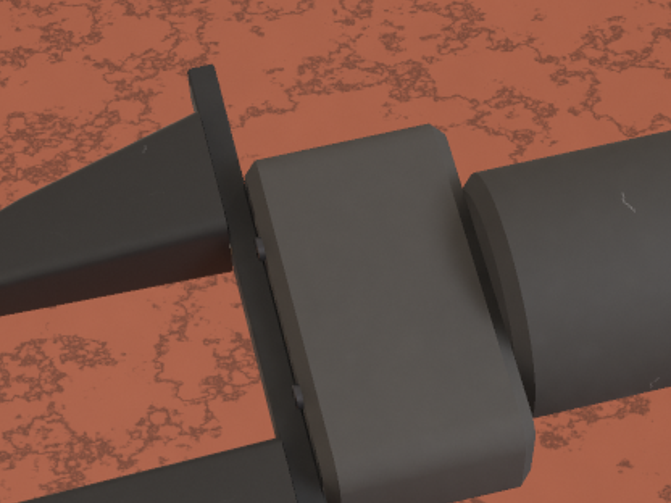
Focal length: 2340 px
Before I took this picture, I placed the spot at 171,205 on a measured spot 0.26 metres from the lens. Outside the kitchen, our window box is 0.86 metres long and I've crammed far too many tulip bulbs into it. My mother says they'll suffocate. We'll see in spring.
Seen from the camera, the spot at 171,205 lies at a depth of 0.26 metres.
